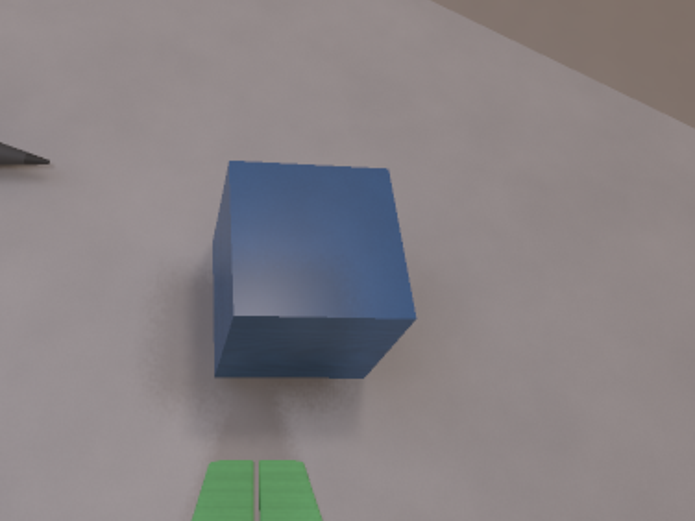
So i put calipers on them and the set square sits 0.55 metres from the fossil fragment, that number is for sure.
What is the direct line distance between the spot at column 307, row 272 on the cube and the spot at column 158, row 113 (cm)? Around 11.8 cm.
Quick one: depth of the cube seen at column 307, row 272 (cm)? Around 19.3 cm.
